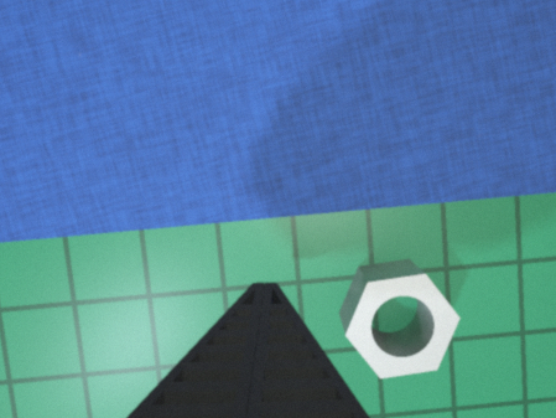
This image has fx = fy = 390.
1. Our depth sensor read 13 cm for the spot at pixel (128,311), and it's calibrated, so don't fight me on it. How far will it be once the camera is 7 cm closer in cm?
That would be 6 cm.
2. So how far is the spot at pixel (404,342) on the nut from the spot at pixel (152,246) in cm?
It comes to 8.3 cm.
